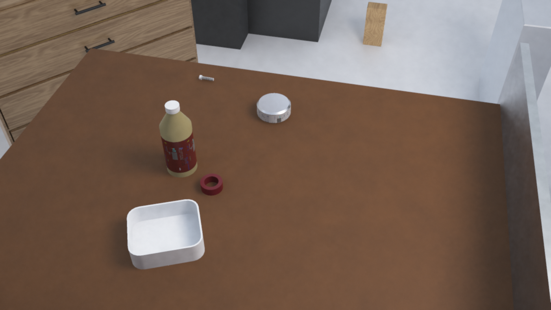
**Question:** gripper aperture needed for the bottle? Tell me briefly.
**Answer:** The width of the bottle is 68 millimeters.

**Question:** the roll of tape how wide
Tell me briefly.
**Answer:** For the roll of tape, the width is 47 millimeters.

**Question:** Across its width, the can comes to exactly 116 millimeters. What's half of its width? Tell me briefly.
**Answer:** That comes to 58 millimeters.

